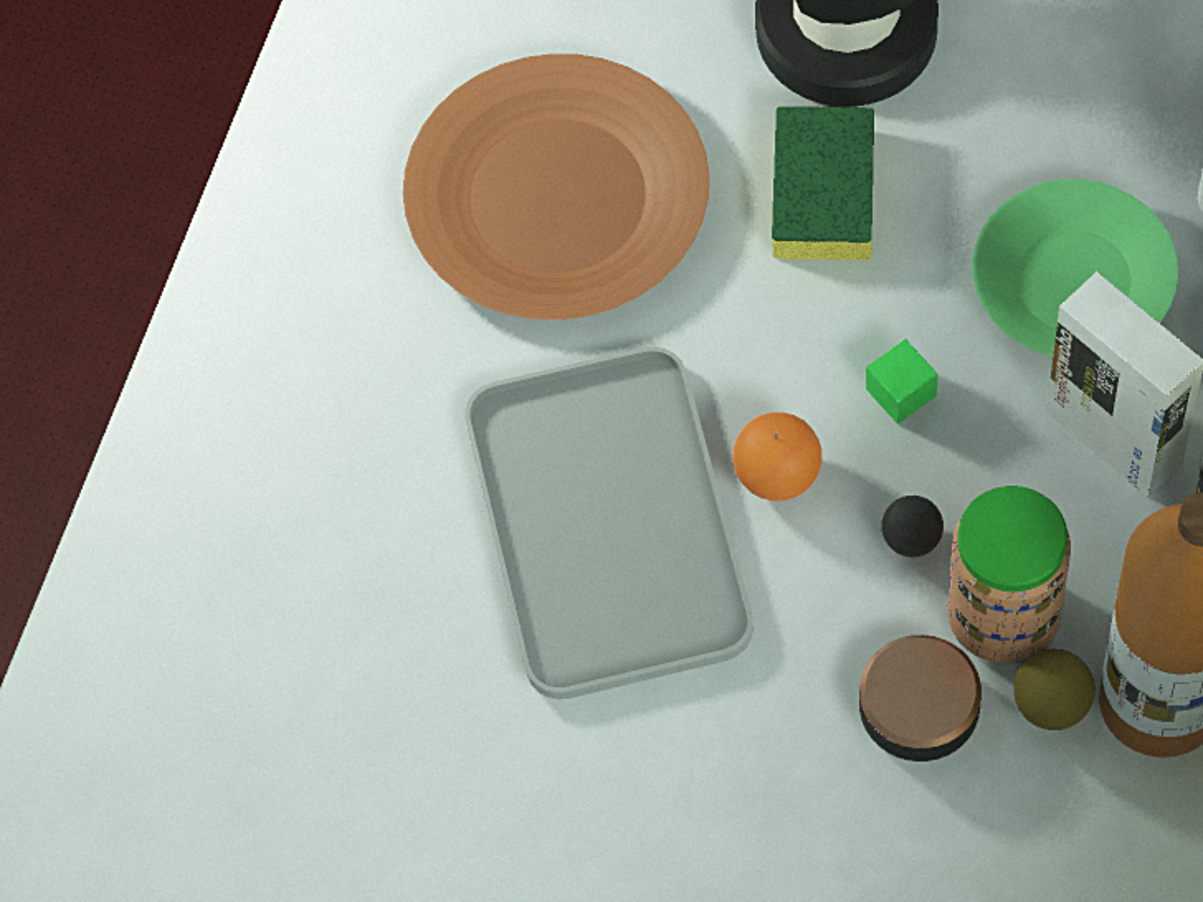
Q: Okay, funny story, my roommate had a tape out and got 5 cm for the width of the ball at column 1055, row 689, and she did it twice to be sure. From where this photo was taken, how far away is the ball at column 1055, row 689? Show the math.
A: Actual size = 5.0 cm (given)
Edge pixels: (1013, 689), (1094, 689)
Size in pixels = 1094 − 1013 = 81 px
Focal length ≈ 3430 px
Depth = focal length × actual size / size in pixels = 3430 × 5.0 / 81 = 211.7 cm
